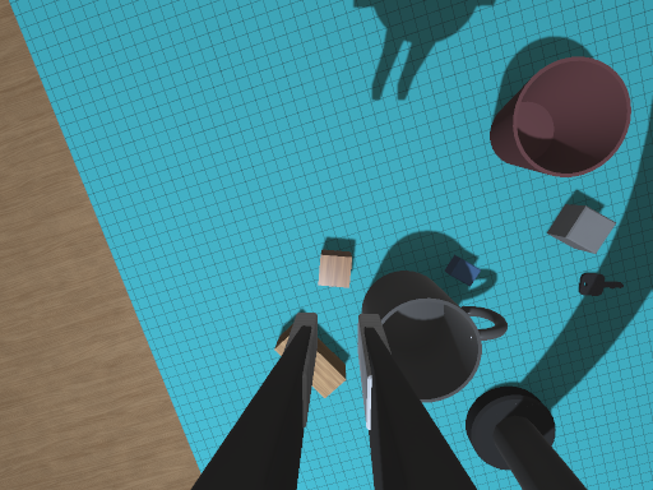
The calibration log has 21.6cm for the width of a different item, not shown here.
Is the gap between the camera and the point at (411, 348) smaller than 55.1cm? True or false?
True

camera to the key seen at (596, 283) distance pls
37.1cm

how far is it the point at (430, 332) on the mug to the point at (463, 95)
24.3cm

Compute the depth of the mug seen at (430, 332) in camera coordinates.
38.3cm

